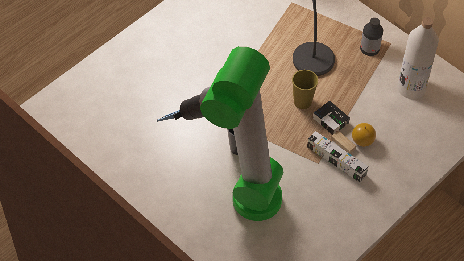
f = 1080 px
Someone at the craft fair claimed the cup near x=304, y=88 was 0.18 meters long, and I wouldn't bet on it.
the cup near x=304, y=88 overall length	0.12 meters.
